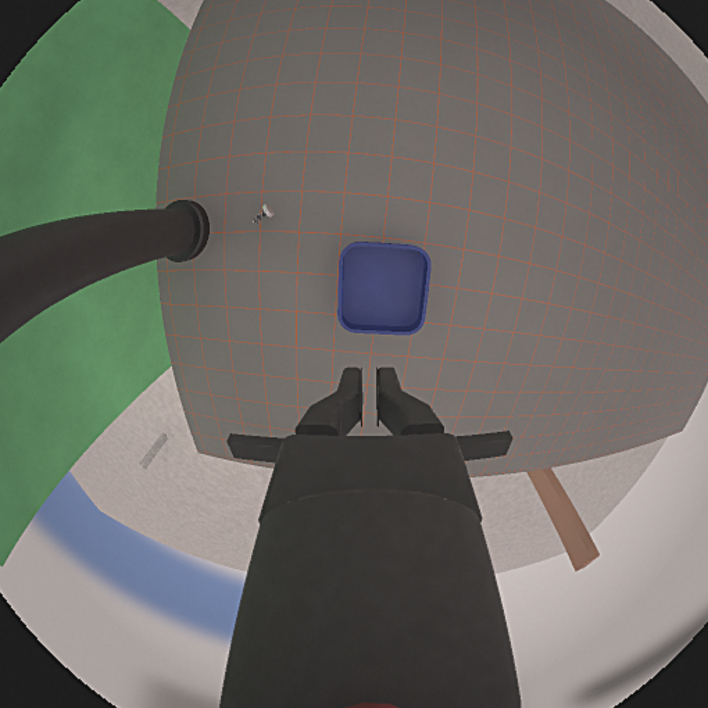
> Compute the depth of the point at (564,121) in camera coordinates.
21.7 centimeters.
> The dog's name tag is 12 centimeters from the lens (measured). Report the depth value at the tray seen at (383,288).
34.9 centimeters.
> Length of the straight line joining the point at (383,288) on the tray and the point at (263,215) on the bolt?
18.3 centimeters.
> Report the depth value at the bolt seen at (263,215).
30.3 centimeters.
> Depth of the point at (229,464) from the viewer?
185.9 centimeters.
